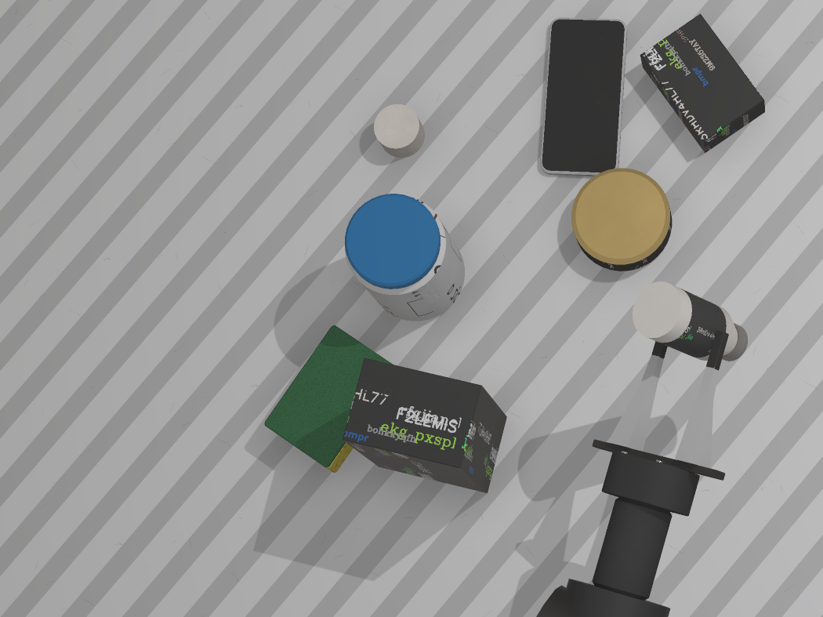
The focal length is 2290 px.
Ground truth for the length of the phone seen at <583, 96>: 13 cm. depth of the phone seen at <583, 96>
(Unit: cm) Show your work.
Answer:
Real size = 13.0 cm (from the question)
Opposite edges: (578, 174), (588, 18)
Size in the image = √((588 - 578)² + (174 - 18)²) = 156 px
Depth = focal length · real size / size in the image = 2290 · 13.0 / 156 = 190.8 cm
